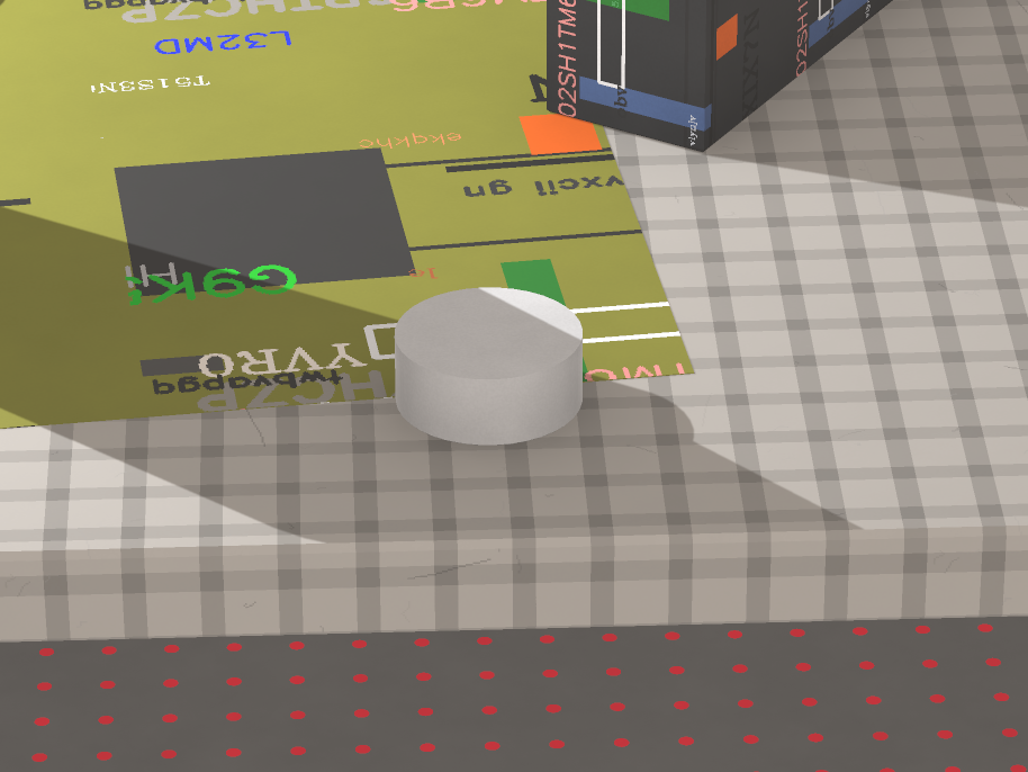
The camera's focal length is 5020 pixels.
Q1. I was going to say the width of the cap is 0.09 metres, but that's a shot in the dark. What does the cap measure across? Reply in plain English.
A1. My estimate is 0.05 metres.

